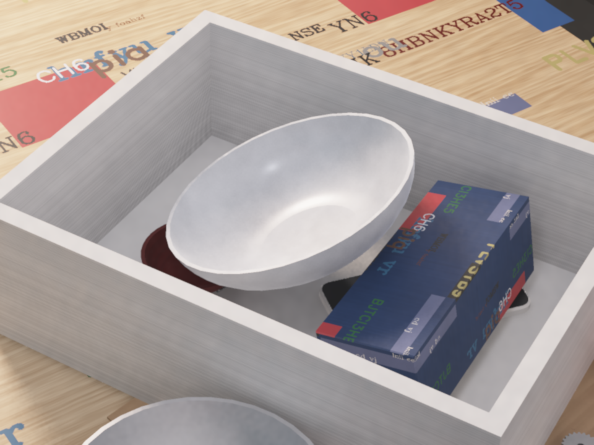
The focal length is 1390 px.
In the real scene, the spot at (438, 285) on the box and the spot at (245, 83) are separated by 11.5 inches, point to point.
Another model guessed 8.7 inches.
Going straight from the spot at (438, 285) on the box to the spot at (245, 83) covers 11.5 inches.
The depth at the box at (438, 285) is 38 inches.
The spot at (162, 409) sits 35.8 inches from the camera.
